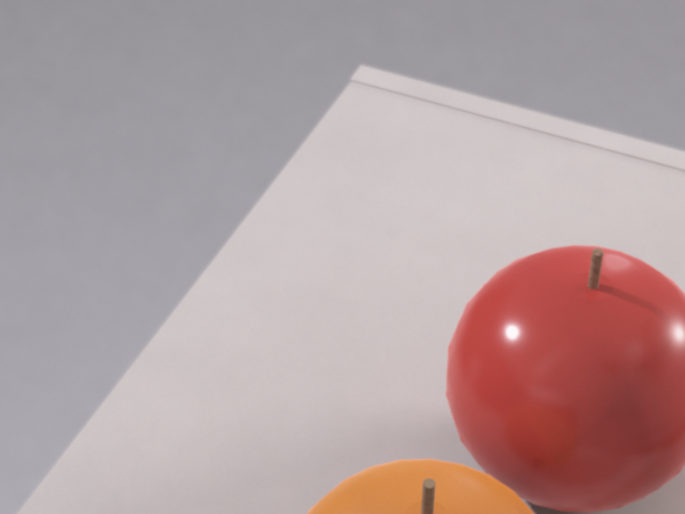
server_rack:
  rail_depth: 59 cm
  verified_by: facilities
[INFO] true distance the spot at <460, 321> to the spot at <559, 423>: 4 cm
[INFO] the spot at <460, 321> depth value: 39 cm
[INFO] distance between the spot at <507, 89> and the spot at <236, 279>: 212 cm
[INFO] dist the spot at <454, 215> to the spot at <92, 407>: 161 cm
